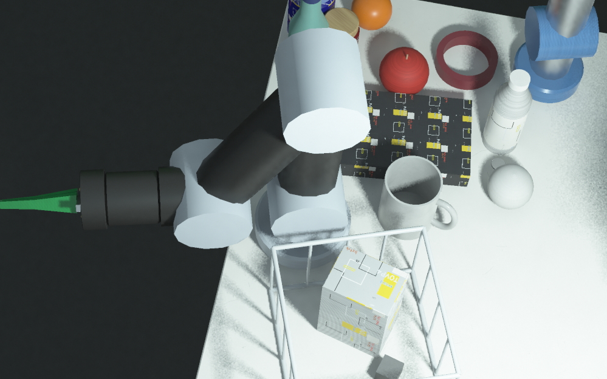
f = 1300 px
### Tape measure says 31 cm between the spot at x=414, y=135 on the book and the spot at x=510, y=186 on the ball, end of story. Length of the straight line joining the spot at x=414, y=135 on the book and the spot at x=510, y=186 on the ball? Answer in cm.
31 cm.

